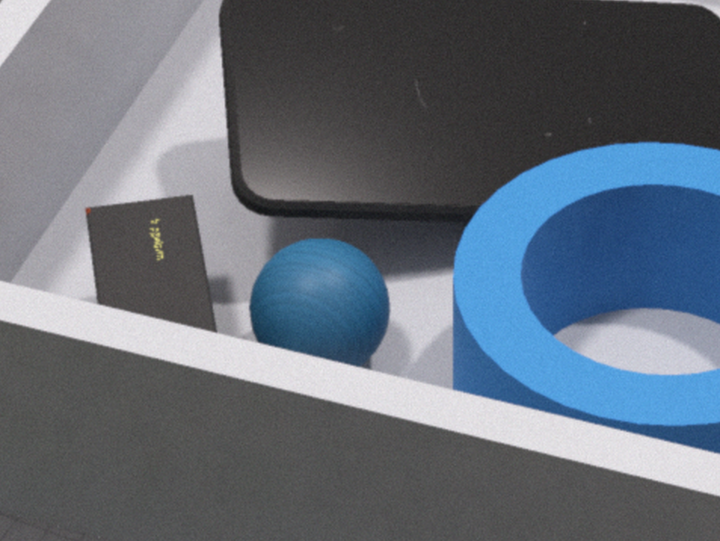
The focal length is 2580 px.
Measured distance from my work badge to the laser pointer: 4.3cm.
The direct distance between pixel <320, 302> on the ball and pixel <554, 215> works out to 6.9cm.
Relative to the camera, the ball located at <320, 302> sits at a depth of 71.1cm.
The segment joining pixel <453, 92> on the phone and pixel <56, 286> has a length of 13.1cm.
